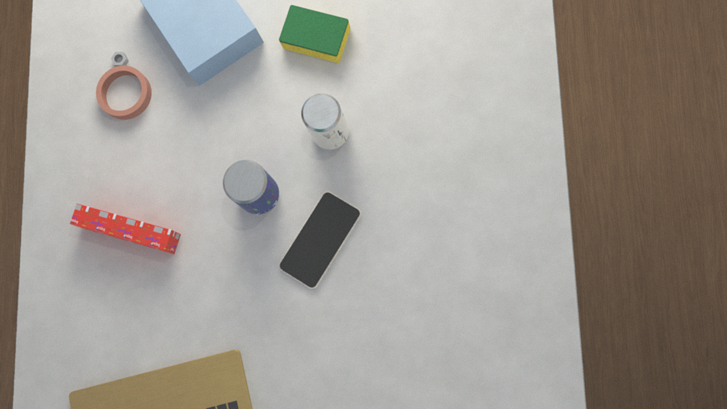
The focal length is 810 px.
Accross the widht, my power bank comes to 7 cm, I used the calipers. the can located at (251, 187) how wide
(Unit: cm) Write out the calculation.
Distance from the camera ≈ 132.1 cm
Edges: (235, 202), (266, 172)
Span in pixels = √((266 - 235)² + (202 - 172)²) = 43 px
Real span = distance from the camera × span in pixels / focal length = 132.1 × 43 / 810 = 7.0 cm
